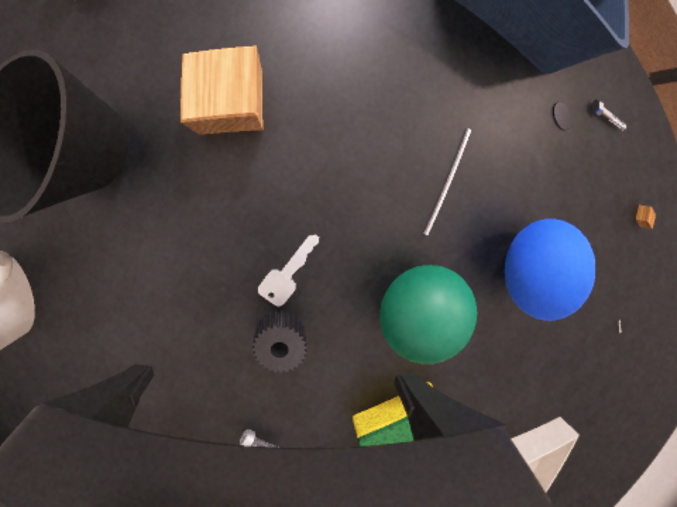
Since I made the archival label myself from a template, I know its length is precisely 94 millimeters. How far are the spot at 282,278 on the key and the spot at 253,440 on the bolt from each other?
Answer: 125 millimeters
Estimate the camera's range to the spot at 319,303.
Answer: 192 millimeters
